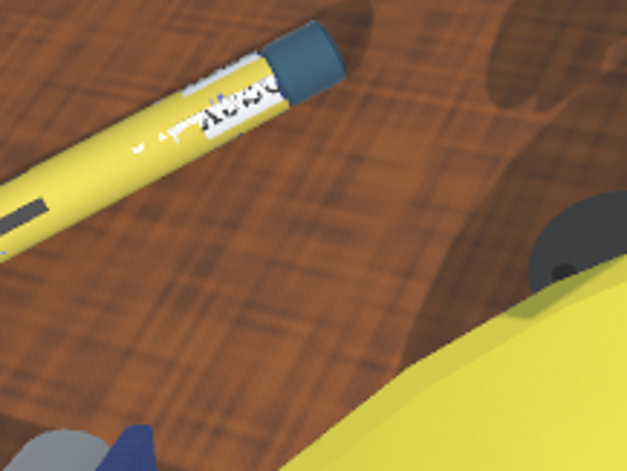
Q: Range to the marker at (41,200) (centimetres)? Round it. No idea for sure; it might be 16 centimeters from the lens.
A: The distance between the lens and the marker at (41,200) is 22 centimeters.
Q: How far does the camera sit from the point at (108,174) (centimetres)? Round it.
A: The camera is separated from the point at (108,174) by 22 centimeters.
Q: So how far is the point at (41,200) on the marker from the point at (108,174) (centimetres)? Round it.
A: The 3D distance between the point at (41,200) on the marker and the point at (108,174) comes to 1 centimeter.
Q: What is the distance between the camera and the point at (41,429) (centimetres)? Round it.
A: The point at (41,429) has a depth from the camera of 21 centimeters.
